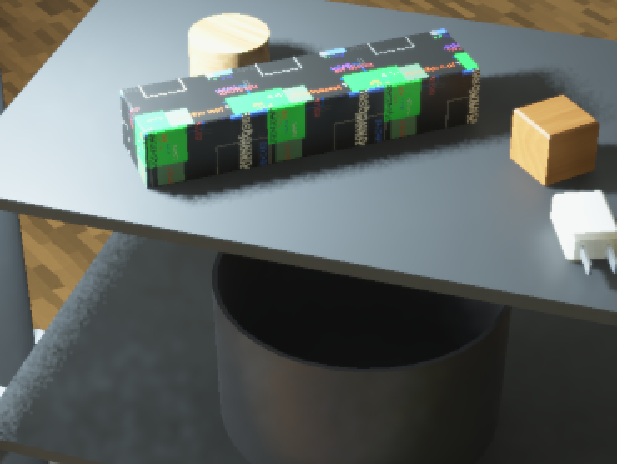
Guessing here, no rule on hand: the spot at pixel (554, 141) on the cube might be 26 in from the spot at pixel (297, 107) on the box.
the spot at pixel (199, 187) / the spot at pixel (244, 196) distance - 1 in
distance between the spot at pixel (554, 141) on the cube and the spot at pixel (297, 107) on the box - 5 in
